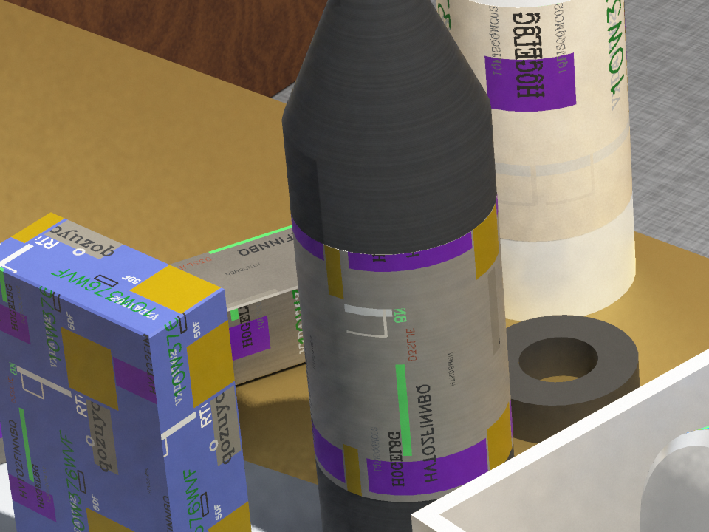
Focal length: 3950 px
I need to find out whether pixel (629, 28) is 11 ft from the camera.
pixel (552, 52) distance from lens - 5 ft
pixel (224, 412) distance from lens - 5 ft
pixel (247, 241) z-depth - 5 ft
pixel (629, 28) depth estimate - 10 ft
